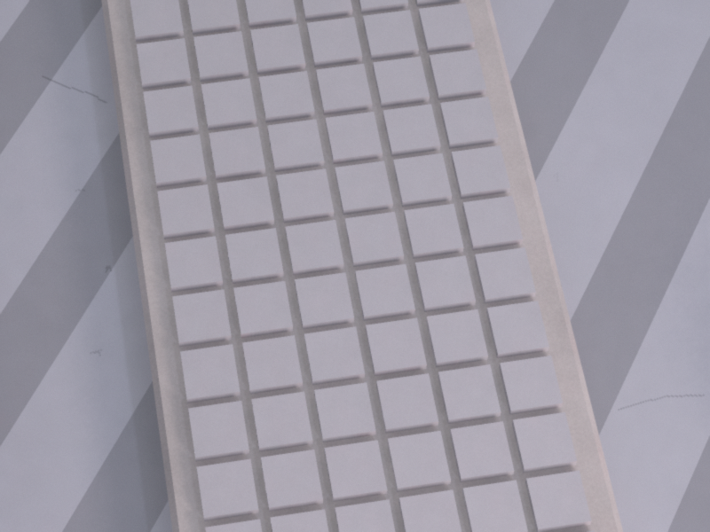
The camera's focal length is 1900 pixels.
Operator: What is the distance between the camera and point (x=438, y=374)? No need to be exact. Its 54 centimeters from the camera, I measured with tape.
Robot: 54 centimeters
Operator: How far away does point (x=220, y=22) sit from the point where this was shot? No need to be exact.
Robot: around 60 centimeters
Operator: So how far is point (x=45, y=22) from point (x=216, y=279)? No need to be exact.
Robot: around 12 centimeters
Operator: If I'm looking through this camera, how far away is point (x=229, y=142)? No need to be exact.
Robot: around 57 centimeters
